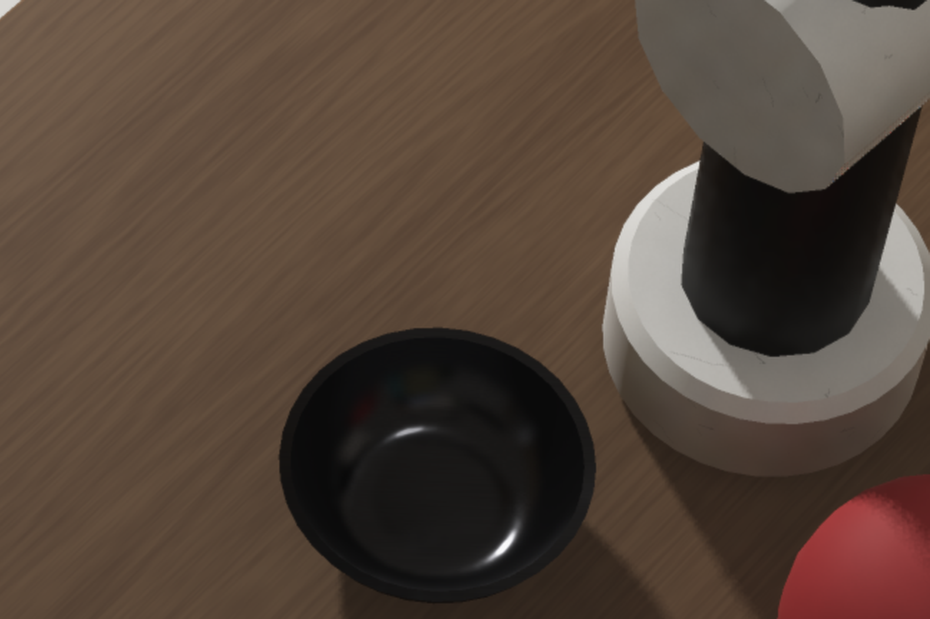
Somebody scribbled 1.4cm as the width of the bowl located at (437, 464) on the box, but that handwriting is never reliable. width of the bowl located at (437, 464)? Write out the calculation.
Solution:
Distance ≈ 95.1 cm
Opposite edges: (280, 465), (595, 465)
Size in the image = 595 - 280 = 315 px
Focal length ≈ 3710 px
Actual size = distance · size in the image / focal length = 95.1 · 315 / 3710 = 8.1 cm
